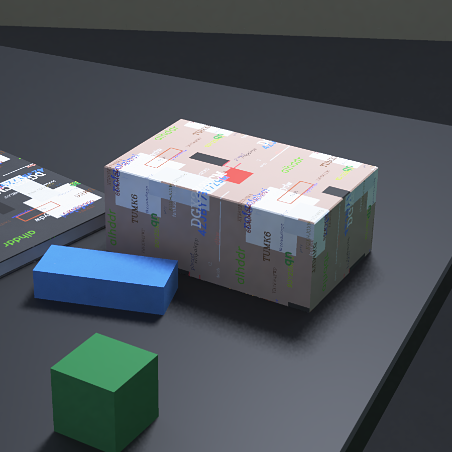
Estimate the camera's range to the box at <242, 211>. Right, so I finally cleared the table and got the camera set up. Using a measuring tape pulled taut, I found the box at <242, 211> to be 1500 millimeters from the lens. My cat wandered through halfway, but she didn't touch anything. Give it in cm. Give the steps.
Depth = 150.0 cm (given)
So the depth is 150.0 cm.
